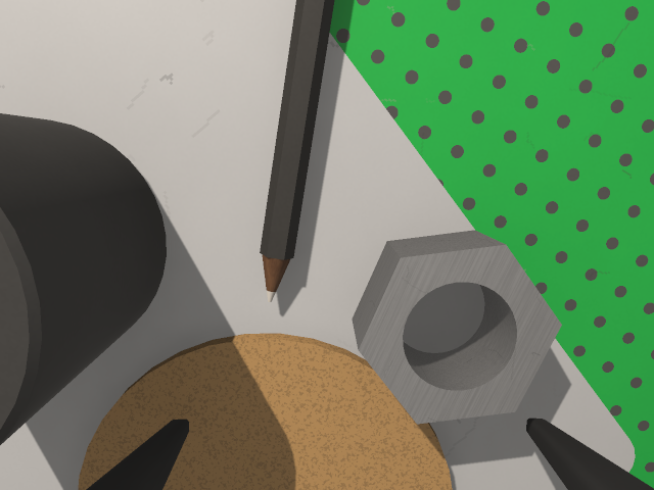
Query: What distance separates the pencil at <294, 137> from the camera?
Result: The depth is 10.7 cm.
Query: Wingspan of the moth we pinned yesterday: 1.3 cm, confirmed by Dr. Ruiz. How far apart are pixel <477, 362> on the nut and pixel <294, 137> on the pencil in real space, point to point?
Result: Straight line: 6.8 cm.
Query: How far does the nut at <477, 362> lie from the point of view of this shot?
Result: Close to 11.3 cm.
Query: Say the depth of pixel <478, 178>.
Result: The camera is 11.7 cm from pixel <478, 178>.
